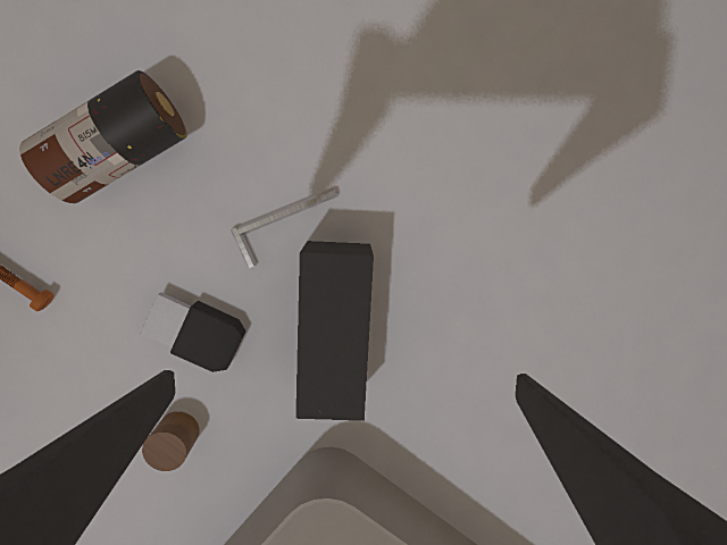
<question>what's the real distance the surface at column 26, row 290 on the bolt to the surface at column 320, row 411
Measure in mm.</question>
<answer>160 mm</answer>
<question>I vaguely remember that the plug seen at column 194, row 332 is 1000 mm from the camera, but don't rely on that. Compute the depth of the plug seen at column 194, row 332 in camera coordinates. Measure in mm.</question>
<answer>237 mm</answer>
